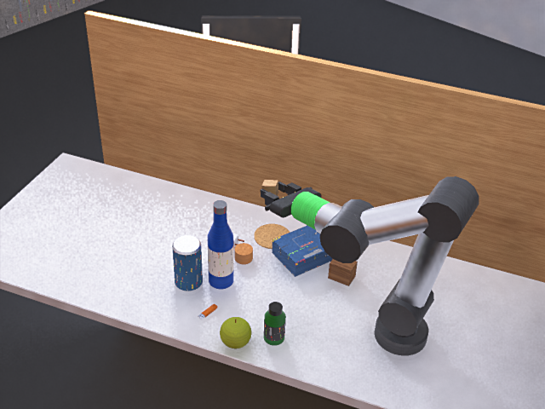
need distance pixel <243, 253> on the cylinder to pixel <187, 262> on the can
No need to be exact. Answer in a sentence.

My estimate is 0.2 meters.

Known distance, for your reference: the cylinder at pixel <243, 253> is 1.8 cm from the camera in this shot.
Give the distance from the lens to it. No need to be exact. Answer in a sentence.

1.8 cm can't be right. It looks like about 1.8 meters.

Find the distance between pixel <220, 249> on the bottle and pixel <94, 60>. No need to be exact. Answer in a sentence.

I get 0.8 meters.

